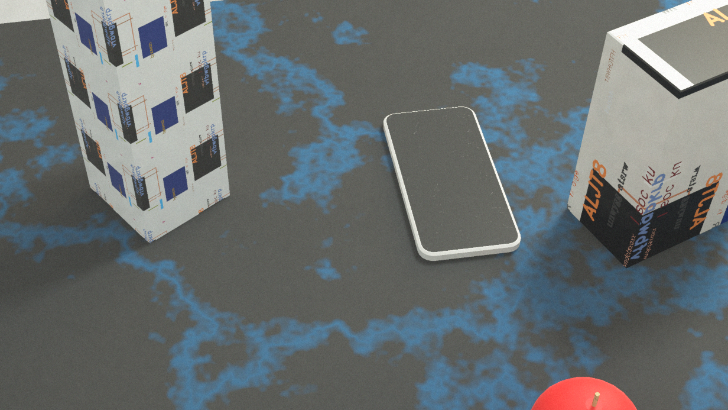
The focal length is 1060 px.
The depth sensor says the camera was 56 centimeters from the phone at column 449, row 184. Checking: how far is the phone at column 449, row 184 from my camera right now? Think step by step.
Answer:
Depth ≈ 56.0 cm (given)
No estimate is needed, so the answer is 56.0 cm.
